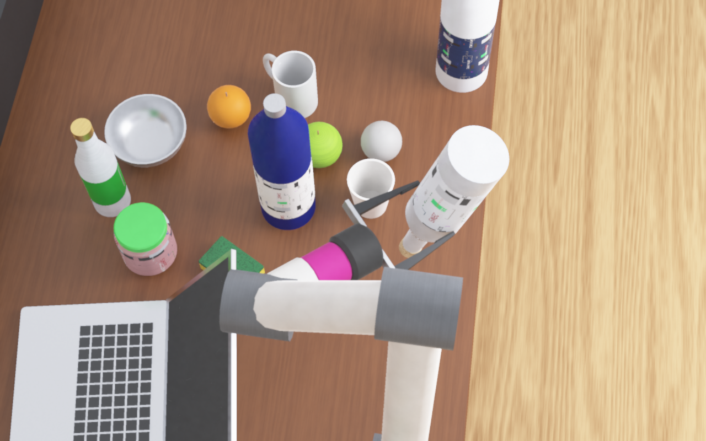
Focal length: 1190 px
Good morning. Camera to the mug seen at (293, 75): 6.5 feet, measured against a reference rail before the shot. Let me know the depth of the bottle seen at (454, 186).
Depth: 4.7 feet.
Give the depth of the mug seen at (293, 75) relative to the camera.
6.5 feet, as you mentioned.
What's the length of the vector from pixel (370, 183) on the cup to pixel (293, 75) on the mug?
0.8 feet
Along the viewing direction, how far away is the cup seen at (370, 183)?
6.2 feet from the camera.
